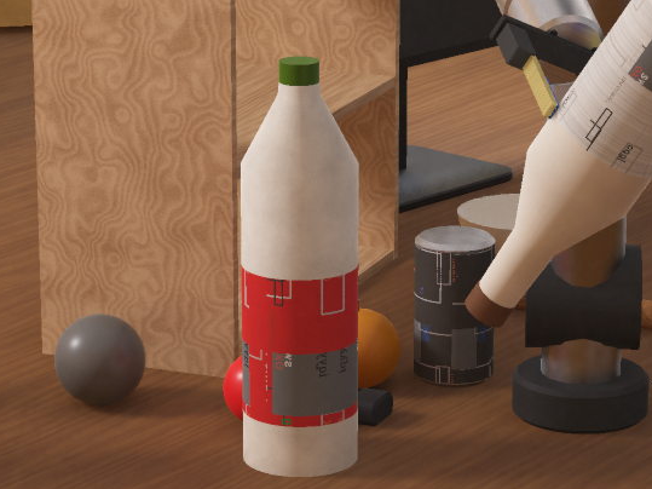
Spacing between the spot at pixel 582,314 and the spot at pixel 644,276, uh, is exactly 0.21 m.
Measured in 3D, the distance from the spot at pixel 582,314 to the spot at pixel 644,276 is 0.21 m.
